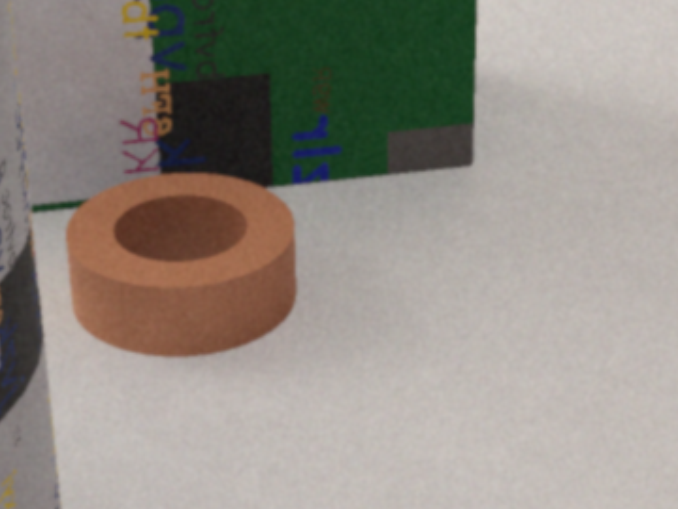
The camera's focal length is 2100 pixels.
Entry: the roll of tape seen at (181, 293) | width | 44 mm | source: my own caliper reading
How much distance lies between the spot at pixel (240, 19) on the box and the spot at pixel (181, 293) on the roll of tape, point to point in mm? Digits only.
72
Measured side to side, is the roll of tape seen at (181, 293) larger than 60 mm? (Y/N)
N
